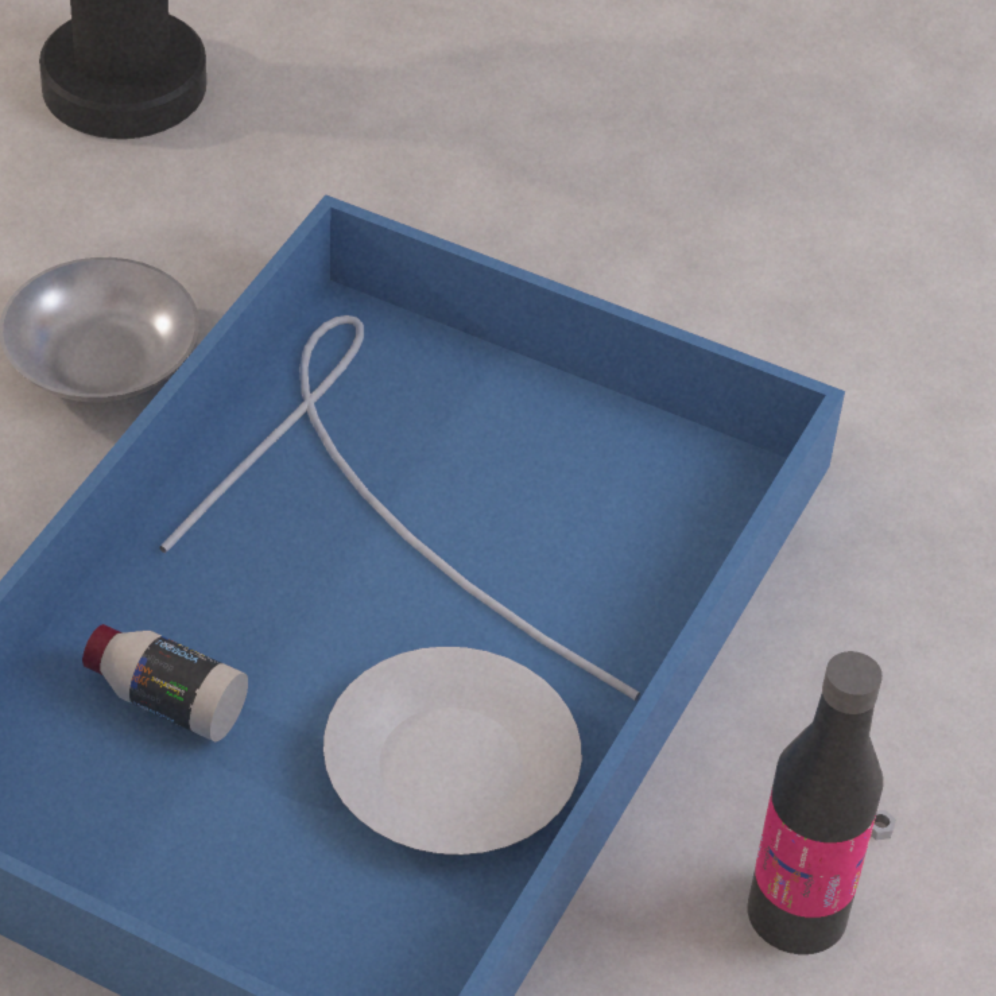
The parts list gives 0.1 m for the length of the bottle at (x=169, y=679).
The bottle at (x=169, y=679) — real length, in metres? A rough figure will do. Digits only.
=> 0.1
